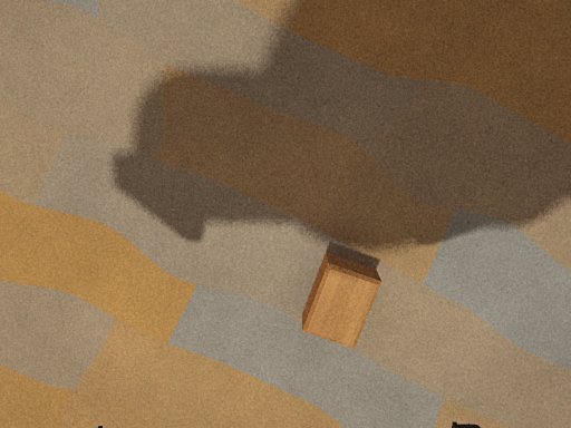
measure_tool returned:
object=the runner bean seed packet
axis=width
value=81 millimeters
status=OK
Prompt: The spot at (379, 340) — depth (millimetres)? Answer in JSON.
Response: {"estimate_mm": 212}

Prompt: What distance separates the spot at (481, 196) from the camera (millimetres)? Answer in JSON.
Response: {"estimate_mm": 199}

